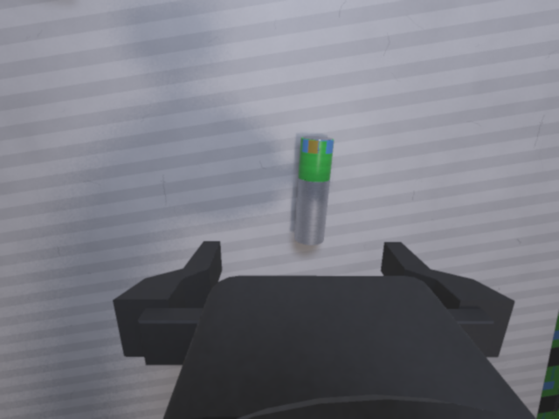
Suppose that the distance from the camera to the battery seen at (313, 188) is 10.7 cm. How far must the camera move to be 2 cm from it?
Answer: 8.7 cm
